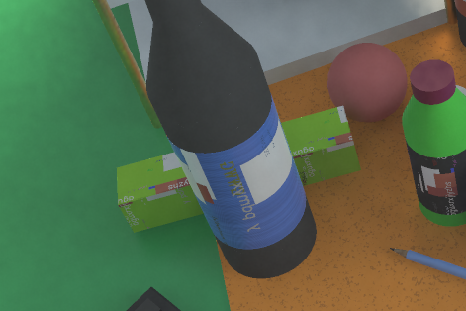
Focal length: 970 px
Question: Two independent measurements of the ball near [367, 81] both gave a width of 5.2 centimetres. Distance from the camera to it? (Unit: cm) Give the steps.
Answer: Actual size ≈ 5.2 cm (as stated)
Endpoints: (339, 54), (395, 110)
Size in pixels = √((395 - 339)² + (110 - 54)²) = 79 px
Distance = focal length × actual size / size in pixels = 970 × 5.2 / 79 = 63.8 cm
